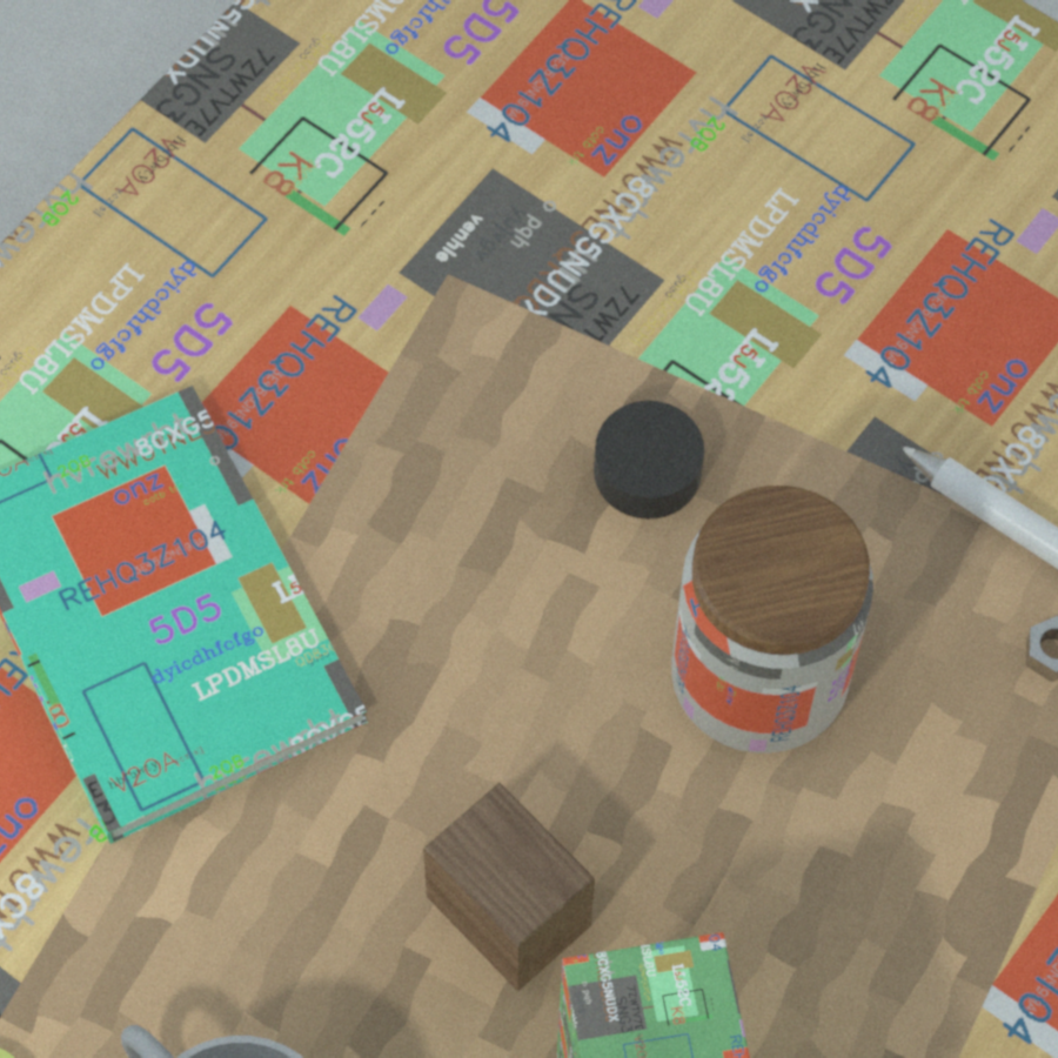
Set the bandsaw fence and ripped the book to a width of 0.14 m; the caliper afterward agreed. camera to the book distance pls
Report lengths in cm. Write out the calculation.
Physical span ≈ 14.0 cm (as stated)
Endpoints: (27, 671), (279, 549)
Span in the image = √((279 − 27)² + (671 − 549)²) = 280 px
Focal length ≈ 3020 px
Depth = focal length × physical span / span in the image = 3020 × 14.0 / 280 = 151.0 cm
